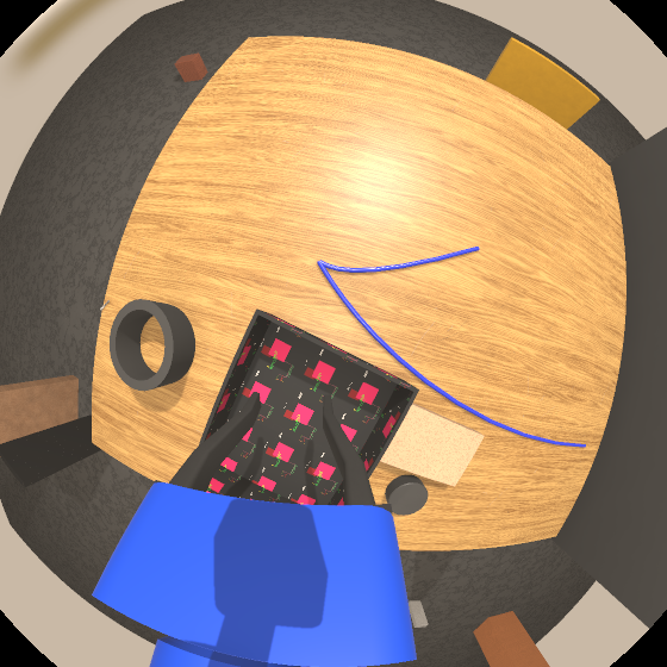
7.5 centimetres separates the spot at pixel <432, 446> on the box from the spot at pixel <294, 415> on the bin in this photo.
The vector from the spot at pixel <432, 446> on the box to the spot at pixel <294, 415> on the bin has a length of 7.5 centimetres.
